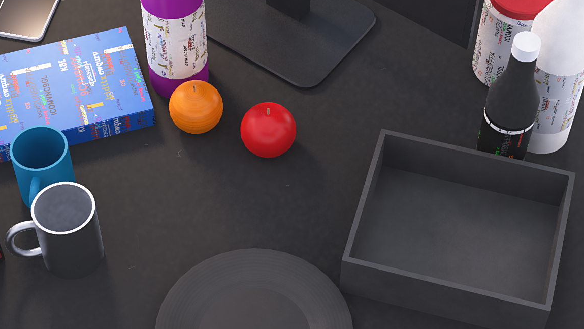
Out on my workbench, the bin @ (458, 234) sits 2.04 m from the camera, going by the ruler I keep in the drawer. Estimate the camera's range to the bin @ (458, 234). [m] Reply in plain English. It's 2.04 m away.
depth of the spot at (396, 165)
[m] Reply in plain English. The depth is 2.11 m.
